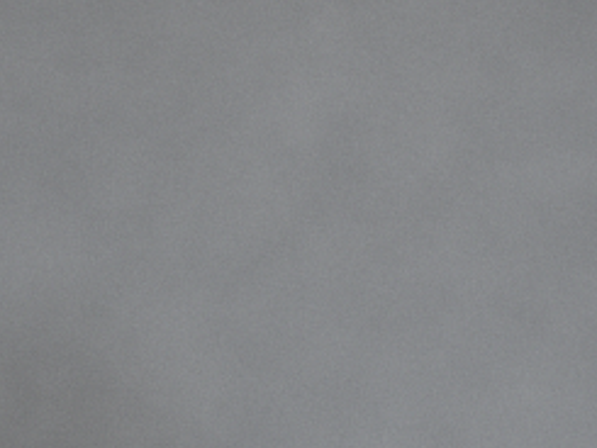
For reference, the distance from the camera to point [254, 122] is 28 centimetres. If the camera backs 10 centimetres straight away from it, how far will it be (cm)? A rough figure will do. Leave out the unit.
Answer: 38
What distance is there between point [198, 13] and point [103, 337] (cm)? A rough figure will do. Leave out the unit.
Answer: 12
